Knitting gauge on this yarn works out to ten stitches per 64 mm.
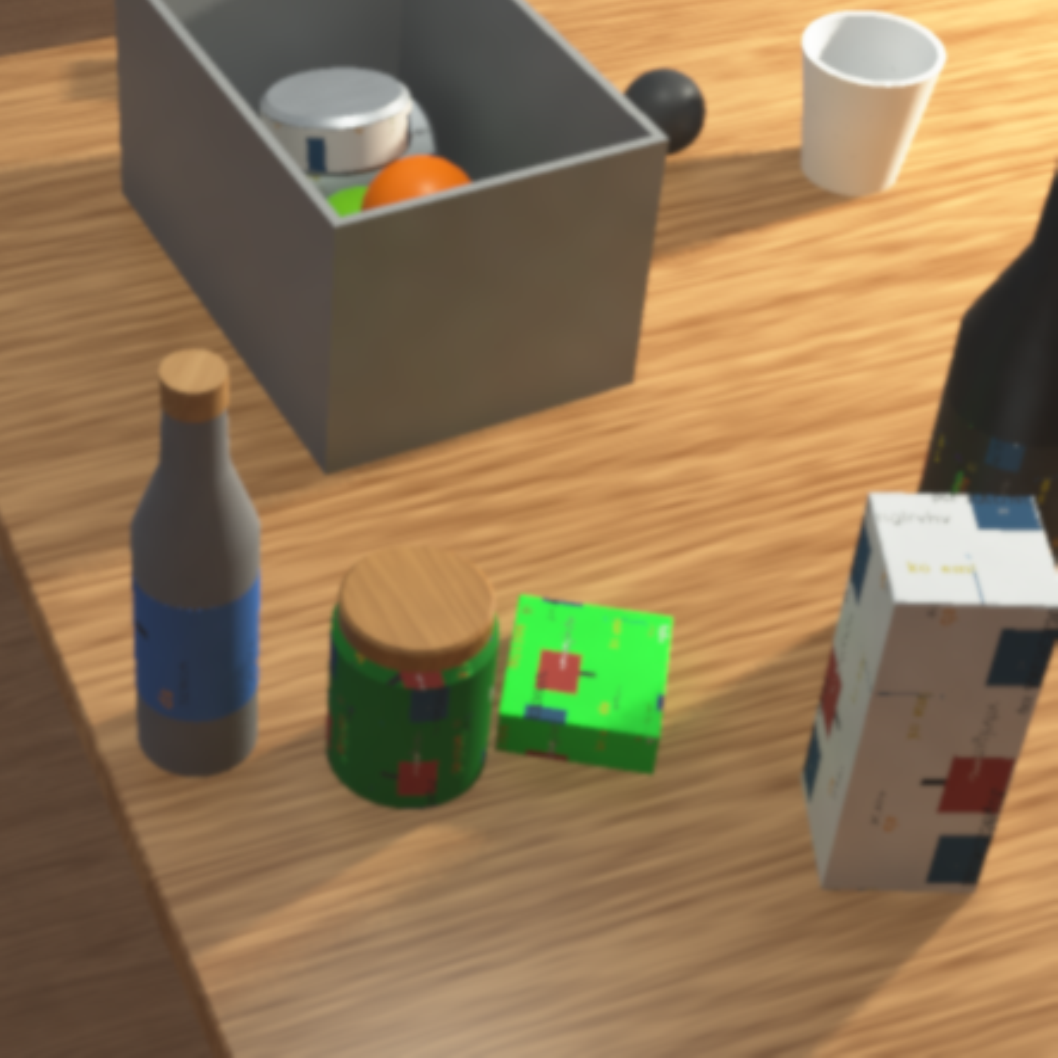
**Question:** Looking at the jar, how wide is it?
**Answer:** around 77 mm

